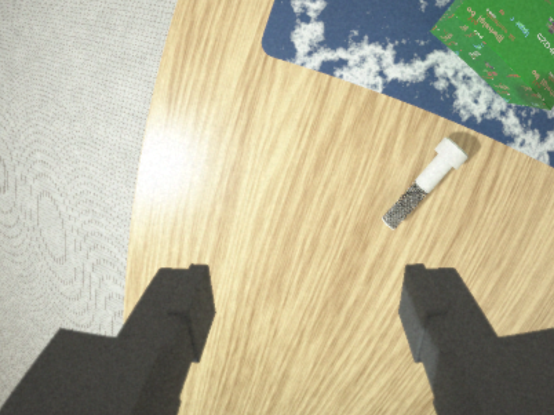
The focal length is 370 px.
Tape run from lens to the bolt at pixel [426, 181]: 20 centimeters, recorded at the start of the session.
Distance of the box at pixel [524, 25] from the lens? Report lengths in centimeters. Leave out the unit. 12.4
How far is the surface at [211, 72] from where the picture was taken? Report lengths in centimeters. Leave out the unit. 22.1
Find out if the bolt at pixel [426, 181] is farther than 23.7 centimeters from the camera no
